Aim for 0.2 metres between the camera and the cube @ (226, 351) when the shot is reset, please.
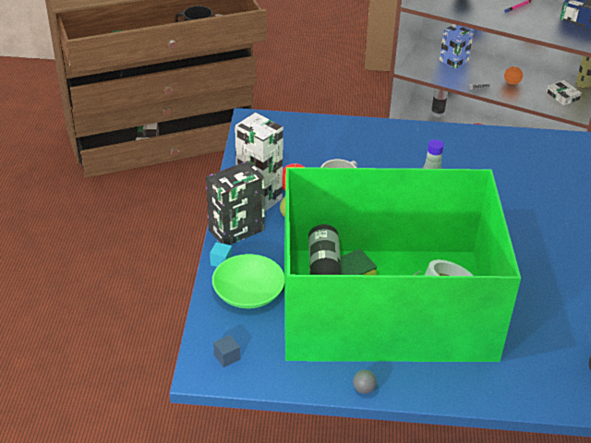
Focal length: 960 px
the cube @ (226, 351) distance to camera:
1.75 metres
